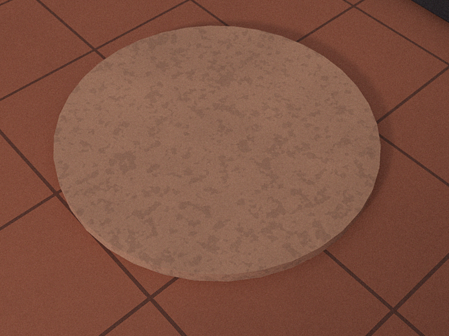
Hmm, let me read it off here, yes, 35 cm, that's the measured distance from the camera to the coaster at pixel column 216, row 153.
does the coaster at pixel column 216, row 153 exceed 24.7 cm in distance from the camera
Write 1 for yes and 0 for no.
1
